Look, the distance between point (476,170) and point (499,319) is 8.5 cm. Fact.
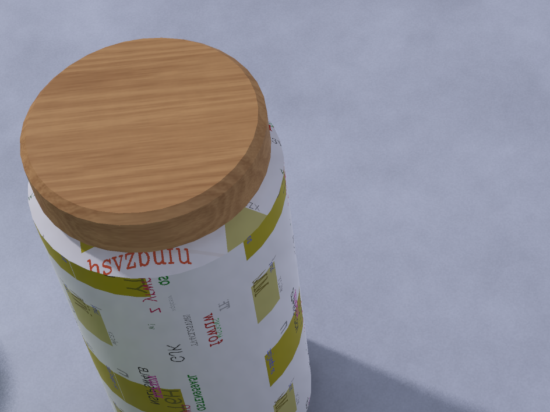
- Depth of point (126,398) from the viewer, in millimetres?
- about 418 mm
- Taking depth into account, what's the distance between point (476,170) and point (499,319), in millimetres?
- 85 mm
